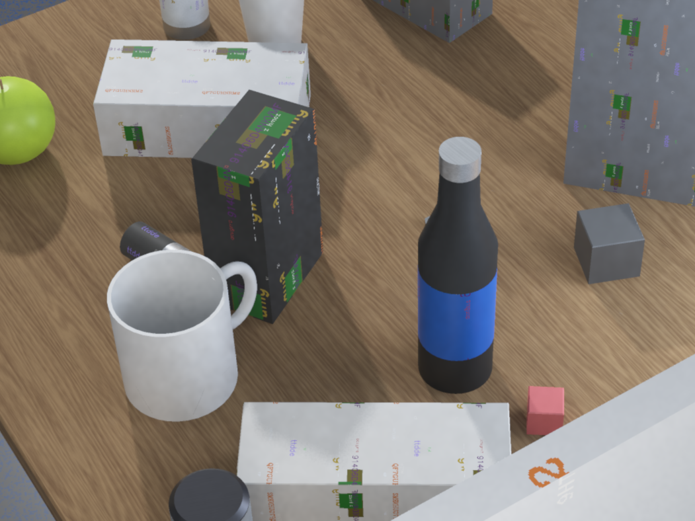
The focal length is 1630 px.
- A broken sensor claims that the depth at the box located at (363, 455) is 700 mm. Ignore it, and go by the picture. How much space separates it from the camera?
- 1171 mm
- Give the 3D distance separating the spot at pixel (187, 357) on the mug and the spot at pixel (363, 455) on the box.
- 160 mm
